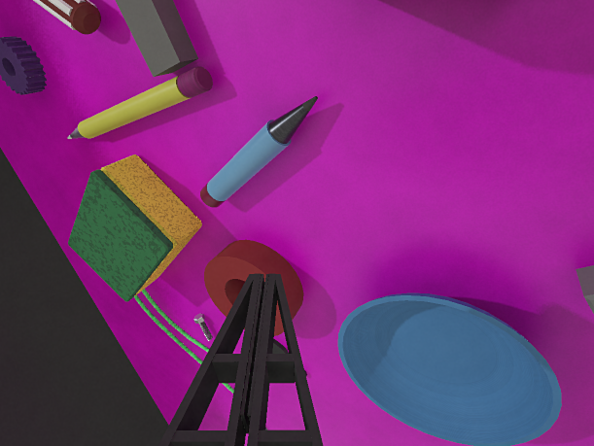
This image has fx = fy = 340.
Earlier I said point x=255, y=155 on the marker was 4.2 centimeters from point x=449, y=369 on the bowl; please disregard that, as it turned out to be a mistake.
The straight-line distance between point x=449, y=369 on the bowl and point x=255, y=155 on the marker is 16 centimeters.
